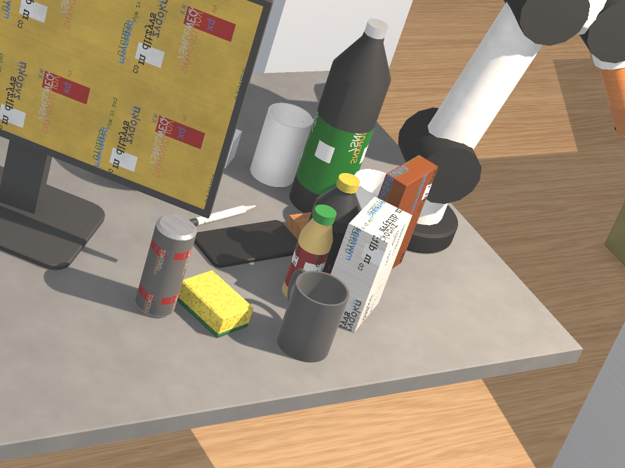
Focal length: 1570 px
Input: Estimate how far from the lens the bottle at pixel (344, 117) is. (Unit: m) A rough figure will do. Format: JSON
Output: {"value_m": 2.2}
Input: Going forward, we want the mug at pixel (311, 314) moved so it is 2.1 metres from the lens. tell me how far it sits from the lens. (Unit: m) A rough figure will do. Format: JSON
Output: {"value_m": 2}
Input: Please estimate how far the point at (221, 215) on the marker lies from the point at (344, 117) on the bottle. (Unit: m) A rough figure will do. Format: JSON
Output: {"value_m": 0.2}
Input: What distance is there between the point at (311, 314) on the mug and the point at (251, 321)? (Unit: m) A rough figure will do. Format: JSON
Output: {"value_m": 0.1}
